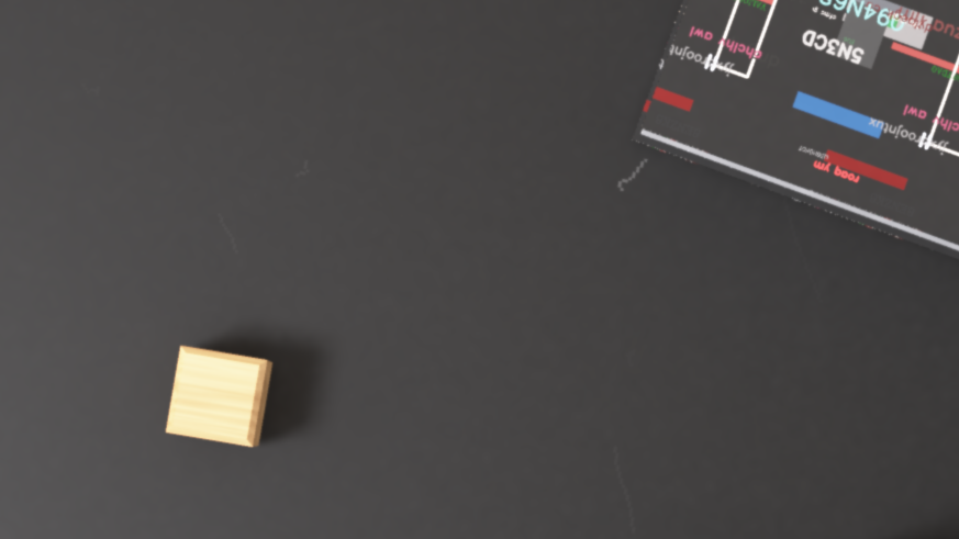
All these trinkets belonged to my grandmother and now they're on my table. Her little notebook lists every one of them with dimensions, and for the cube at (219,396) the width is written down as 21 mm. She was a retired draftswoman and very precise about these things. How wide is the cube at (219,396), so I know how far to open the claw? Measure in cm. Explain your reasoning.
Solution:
Physical size = 2.1 cm (as stated)
There's nothing to calculate: the width is 2.1 cm.
